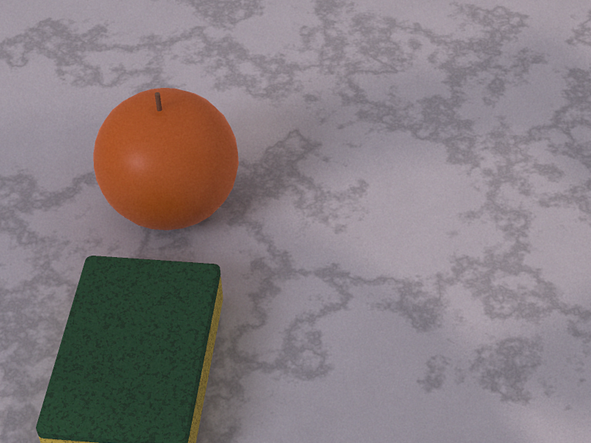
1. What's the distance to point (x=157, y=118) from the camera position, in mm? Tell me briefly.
Point (x=157, y=118) has a depth from the camera of 584 millimeters.
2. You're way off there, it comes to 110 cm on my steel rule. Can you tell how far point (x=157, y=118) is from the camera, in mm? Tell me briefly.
The distance between the lens and point (x=157, y=118) is 1100 millimeters.
